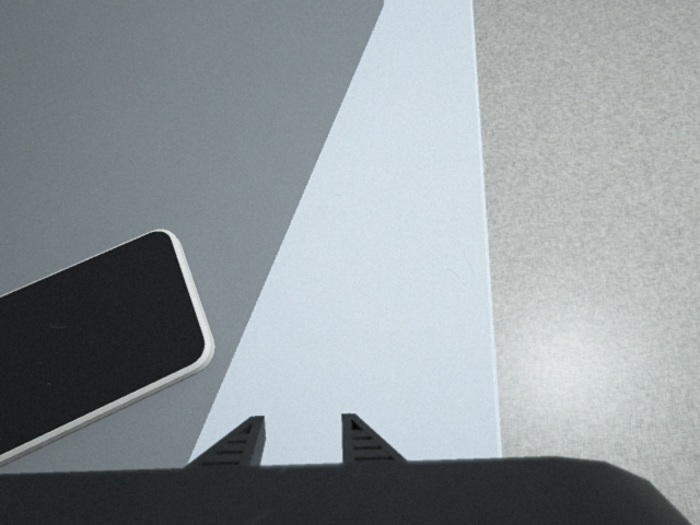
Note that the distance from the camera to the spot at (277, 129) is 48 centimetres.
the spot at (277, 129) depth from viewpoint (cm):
48
